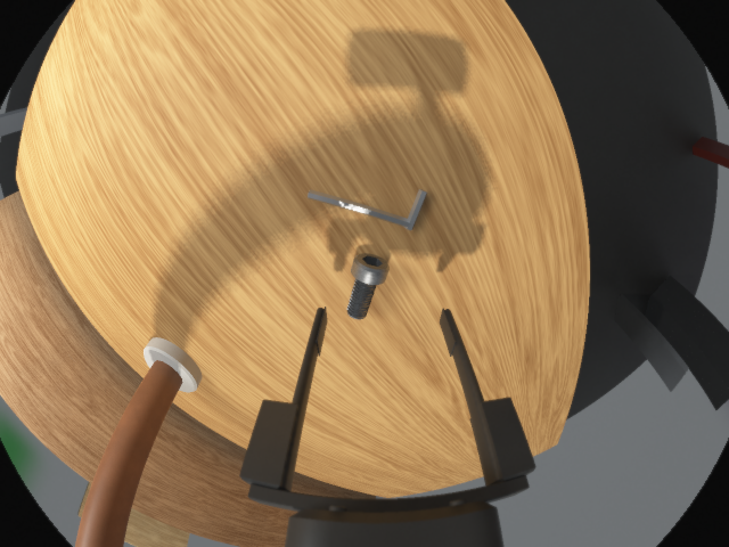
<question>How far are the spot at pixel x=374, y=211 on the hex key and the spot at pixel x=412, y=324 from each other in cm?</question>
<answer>10.5 cm.</answer>
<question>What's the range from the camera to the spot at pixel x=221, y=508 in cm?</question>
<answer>29.2 cm.</answer>
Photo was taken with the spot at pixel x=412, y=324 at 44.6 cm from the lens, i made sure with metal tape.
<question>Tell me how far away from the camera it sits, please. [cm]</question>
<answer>44.6 cm.</answer>
